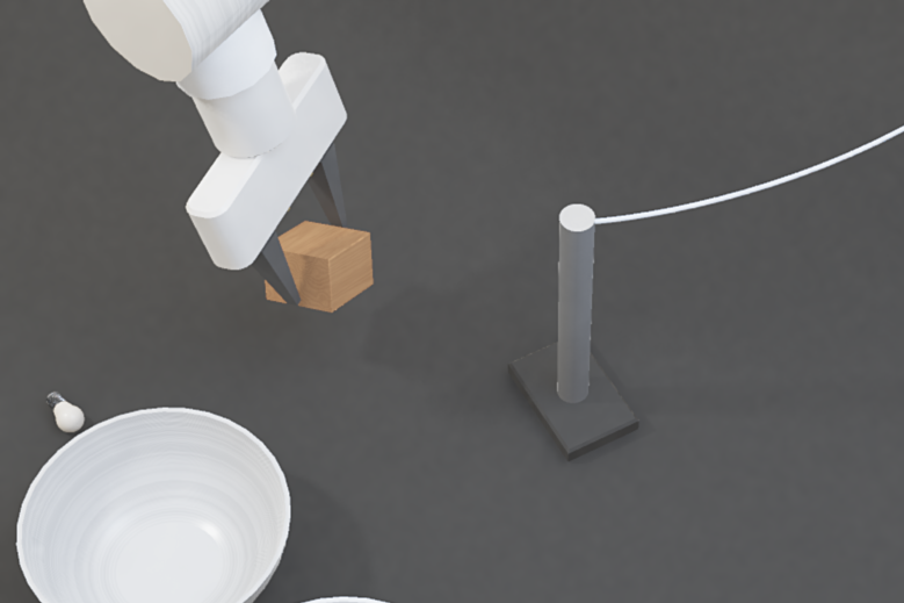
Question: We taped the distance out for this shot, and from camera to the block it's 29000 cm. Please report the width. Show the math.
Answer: 29000 cm can't be right, so I'll go by the picture.
Distance ≈ 134.4 cm
Endpoints: (293, 274), (370, 250)
Apparent size = √((370 - 293)² + (274 - 250)²) = 81 px
Focal length ≈ 1880 px
Actual size = distance · apparent size / focal length = 134.4 · 81 / 1880 = 5.8 cm
